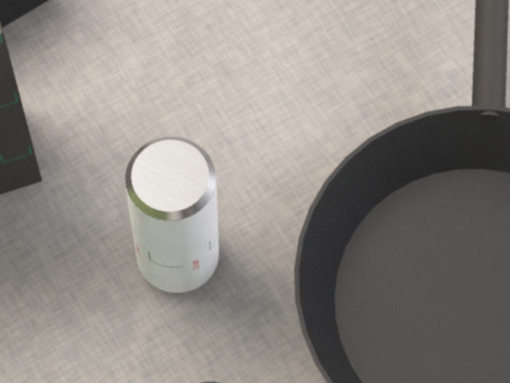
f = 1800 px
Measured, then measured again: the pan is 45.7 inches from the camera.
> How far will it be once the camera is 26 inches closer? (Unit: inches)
19.7 inches
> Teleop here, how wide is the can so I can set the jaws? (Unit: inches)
2 inches
